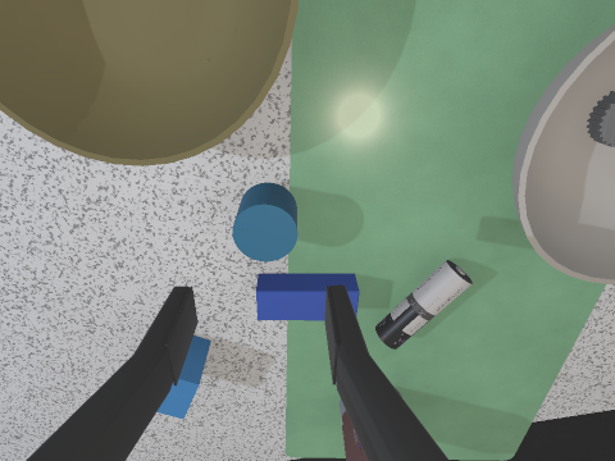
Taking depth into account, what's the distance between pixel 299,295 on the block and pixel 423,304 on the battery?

about 8.2 cm

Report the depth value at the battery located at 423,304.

about 23.8 cm

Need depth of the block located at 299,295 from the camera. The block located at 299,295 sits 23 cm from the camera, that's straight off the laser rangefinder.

23 cm

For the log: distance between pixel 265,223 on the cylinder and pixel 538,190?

about 15.7 cm

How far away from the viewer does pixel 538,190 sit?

about 21.3 cm

